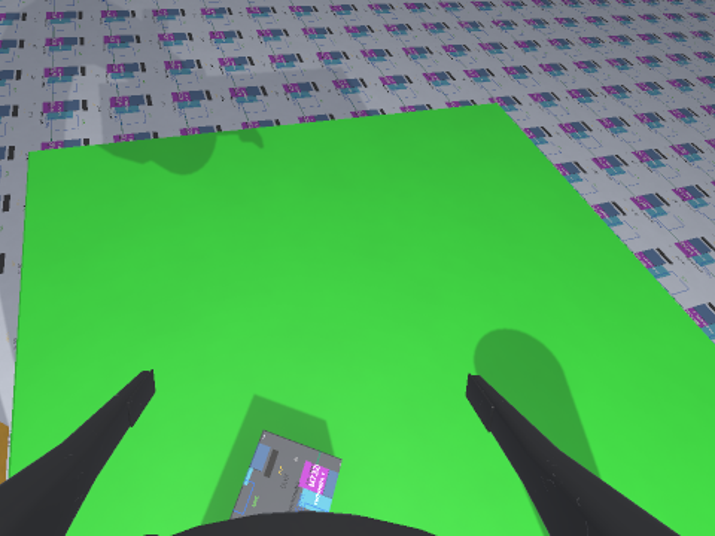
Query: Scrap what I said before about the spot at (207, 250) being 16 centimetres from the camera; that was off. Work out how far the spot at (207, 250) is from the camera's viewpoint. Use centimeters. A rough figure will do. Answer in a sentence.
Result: The spot at (207, 250) is at a depth of 35 centimetres.
